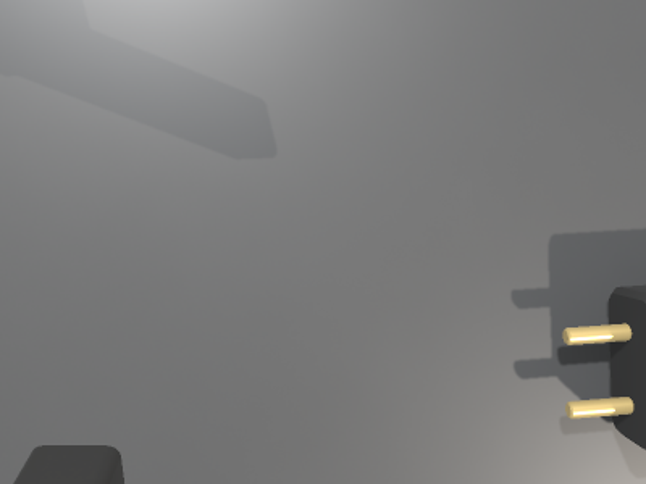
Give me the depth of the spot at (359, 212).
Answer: Approx. 18.5 centimeters
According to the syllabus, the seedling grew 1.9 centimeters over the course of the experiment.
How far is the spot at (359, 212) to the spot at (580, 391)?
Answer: Approx. 7.8 centimeters
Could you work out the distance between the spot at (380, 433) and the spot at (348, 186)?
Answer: Approx. 6.6 centimeters
